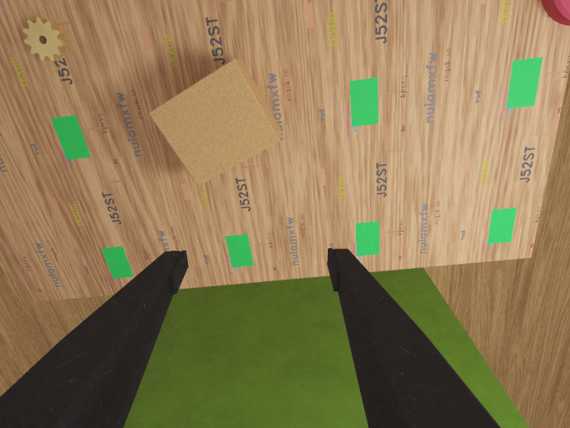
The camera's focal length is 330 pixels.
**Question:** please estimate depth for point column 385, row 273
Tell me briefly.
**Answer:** Around 36.8 in.

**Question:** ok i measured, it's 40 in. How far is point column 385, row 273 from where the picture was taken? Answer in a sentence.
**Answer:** It's 40 in away.

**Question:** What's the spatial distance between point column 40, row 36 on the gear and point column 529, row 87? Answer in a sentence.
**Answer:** It comes to 22.9 in.

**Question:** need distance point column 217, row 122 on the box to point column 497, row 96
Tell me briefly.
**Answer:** 13.4 in

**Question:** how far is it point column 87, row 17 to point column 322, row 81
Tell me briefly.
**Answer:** Straight line: 11.1 in.

